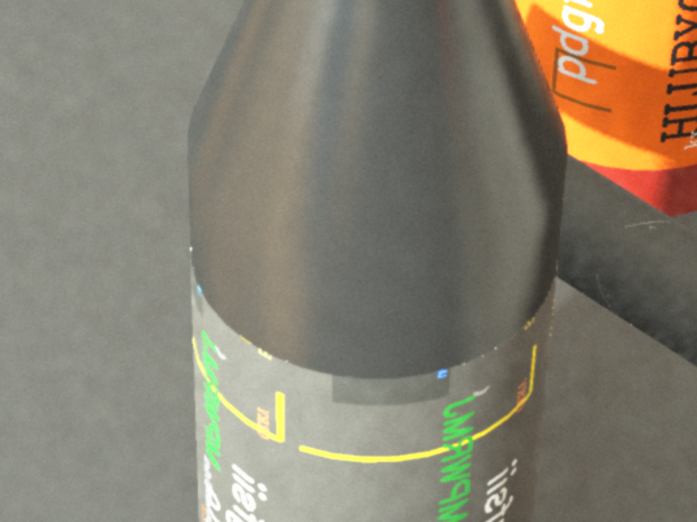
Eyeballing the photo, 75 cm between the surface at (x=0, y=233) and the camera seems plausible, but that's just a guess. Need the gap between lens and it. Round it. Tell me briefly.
The surface at (x=0, y=233) has a depth from the camera of 63 cm.

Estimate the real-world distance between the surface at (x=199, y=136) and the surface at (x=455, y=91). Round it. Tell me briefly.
The surface at (x=199, y=136) and the surface at (x=455, y=91) are 5 cm apart.

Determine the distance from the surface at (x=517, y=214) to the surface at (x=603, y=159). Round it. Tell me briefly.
The 3D distance between the surface at (x=517, y=214) and the surface at (x=603, y=159) comes to 19 cm.

